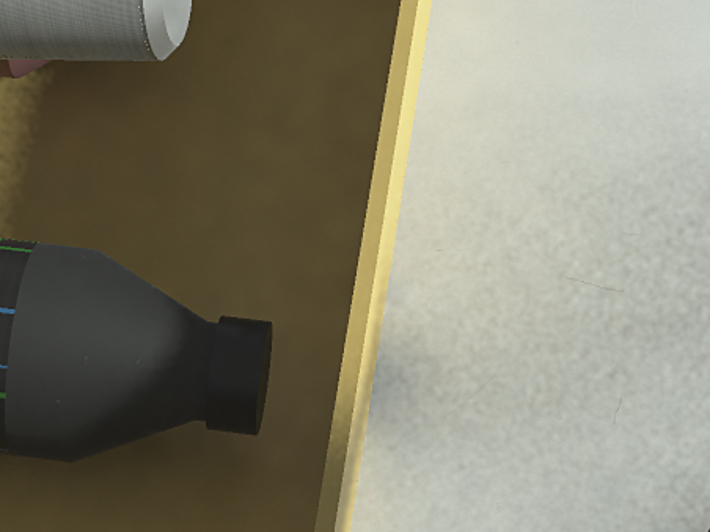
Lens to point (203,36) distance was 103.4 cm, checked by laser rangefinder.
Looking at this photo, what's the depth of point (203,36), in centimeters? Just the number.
103.4

